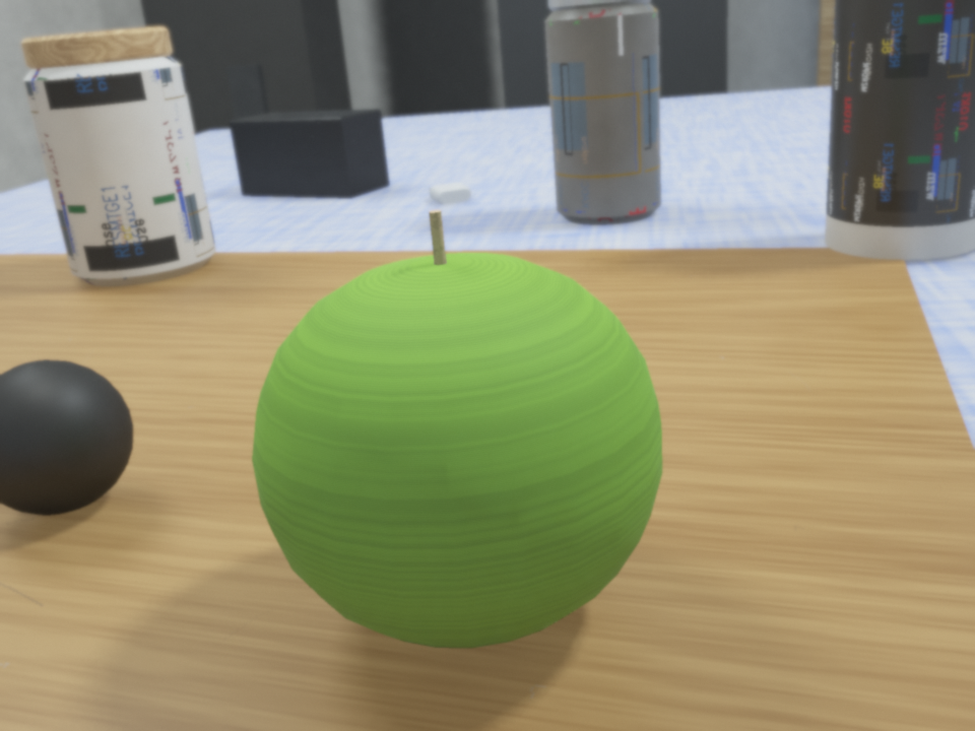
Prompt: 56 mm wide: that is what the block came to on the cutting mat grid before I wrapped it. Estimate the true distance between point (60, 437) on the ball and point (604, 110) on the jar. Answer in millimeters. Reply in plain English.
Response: Straight-line distance, point (60, 437) on the ball to point (604, 110) on the jar: 323 mm.

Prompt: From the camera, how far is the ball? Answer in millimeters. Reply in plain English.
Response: The depth at the ball is 209 mm.

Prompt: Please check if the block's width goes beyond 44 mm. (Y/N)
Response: Y

